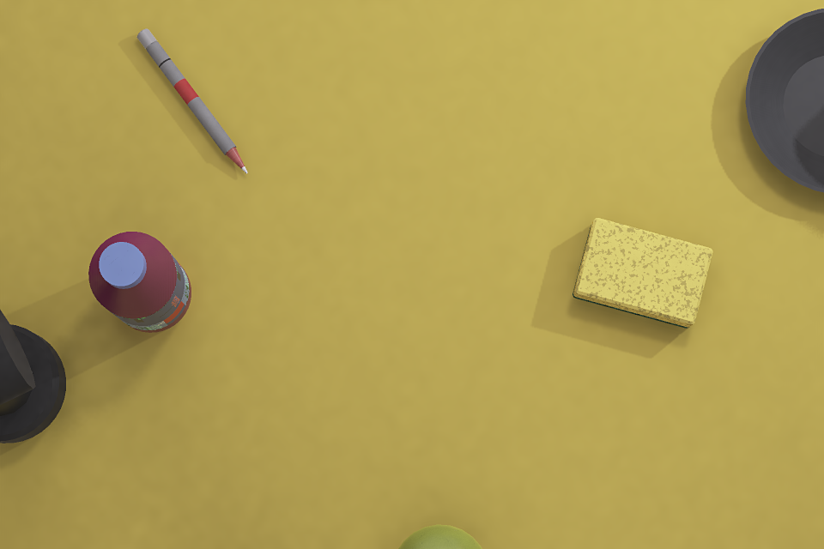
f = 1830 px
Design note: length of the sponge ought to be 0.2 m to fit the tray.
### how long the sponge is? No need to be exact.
around 0.1 m

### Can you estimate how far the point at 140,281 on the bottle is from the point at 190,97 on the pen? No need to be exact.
It's about 0.2 m.

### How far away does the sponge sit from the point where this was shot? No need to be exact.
1.3 m from the camera.

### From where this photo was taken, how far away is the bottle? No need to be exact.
Somewhere near 1.2 m.

